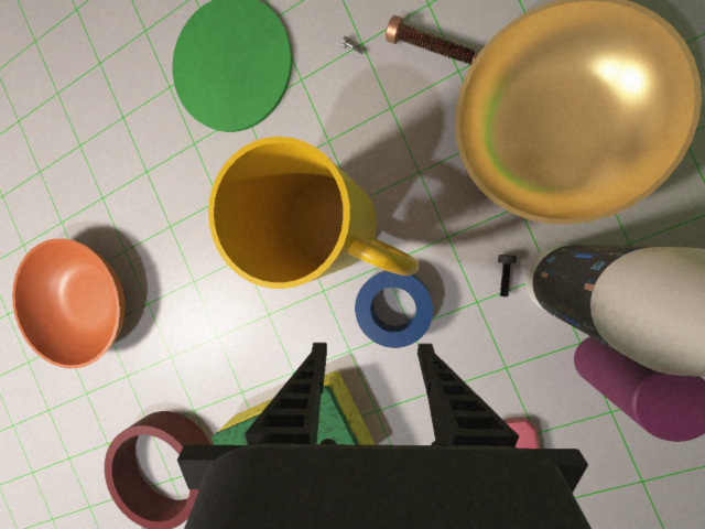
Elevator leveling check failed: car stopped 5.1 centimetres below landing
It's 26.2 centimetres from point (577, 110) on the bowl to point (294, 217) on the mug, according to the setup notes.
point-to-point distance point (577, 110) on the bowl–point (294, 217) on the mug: 26.2 centimetres.
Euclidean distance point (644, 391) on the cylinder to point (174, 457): 45 centimetres.
